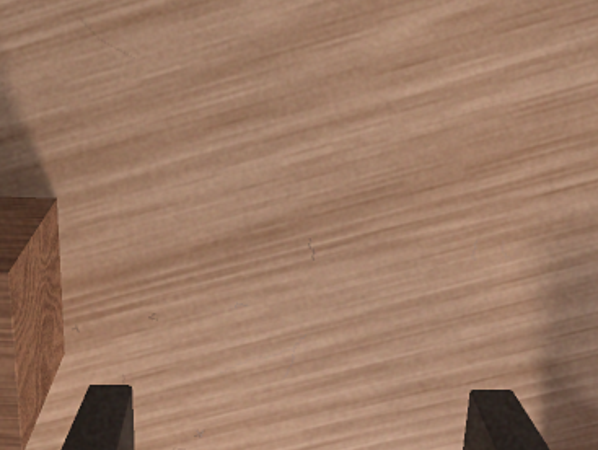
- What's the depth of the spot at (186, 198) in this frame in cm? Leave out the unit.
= 22.8
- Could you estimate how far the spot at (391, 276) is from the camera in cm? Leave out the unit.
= 23.9
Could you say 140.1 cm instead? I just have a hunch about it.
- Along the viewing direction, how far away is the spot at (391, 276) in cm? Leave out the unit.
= 23.9
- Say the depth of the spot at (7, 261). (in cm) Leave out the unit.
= 18.5
